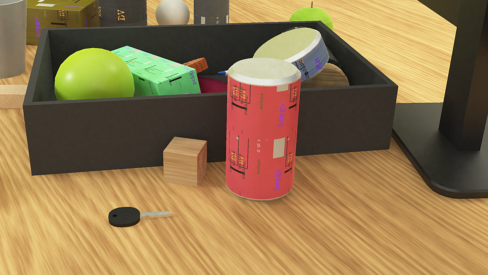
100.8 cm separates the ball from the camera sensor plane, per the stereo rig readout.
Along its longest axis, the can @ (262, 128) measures 12.8 cm.
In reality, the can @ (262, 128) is 6.2 cm wide.
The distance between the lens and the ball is 100.8 cm.
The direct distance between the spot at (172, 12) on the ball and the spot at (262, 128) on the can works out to 52.7 cm.
